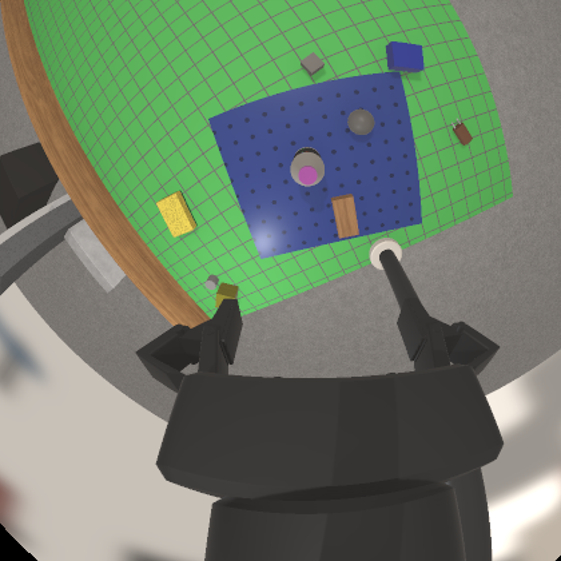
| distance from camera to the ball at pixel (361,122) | 389 mm. |
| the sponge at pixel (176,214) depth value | 573 mm. |
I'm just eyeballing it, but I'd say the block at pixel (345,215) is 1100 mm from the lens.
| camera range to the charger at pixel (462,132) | 380 mm. |
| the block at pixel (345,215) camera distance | 543 mm. |
